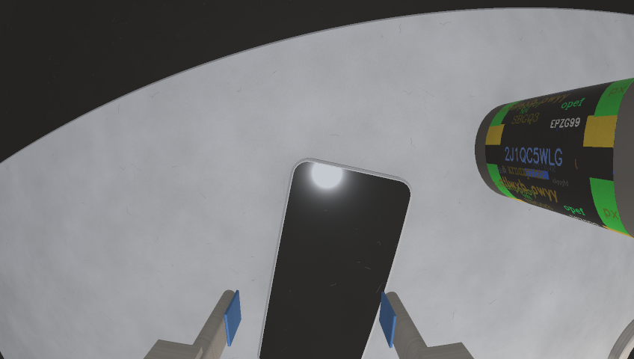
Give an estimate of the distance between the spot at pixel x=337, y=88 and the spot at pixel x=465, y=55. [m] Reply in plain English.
Roughly 0.092 m.
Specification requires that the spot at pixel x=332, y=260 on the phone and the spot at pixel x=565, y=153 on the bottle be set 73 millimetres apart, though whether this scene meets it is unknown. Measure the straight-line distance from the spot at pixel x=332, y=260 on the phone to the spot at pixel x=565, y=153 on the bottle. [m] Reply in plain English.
Looks like 0.144 m.
